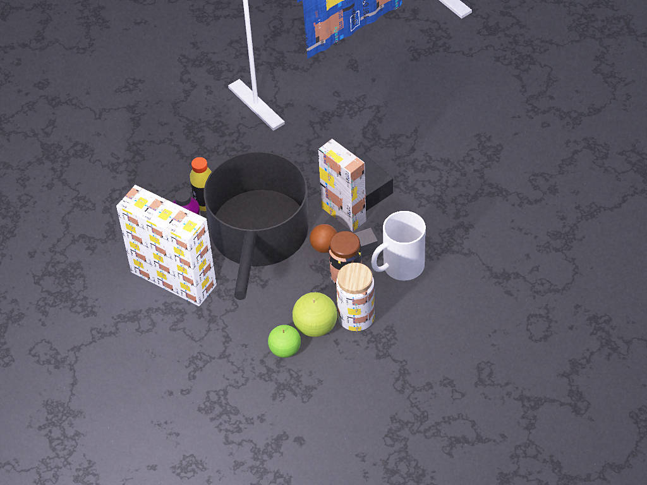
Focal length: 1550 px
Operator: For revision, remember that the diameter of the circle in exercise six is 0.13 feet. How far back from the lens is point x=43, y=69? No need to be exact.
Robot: Approximately 11 feet.
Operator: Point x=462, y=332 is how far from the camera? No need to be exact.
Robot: Approximately 10 feet.
